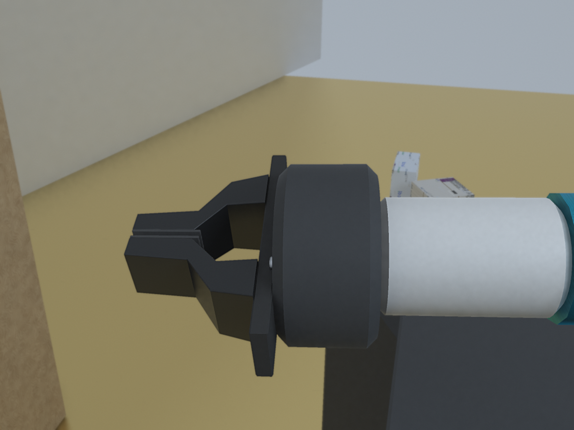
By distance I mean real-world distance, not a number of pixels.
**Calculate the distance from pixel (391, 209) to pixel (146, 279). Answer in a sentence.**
The distance is about 9.2 centimetres.

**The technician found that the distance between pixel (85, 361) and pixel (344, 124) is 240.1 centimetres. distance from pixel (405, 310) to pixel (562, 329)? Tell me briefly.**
29.5 centimetres

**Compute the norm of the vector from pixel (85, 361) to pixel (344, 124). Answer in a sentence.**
I get 240.1 centimetres.

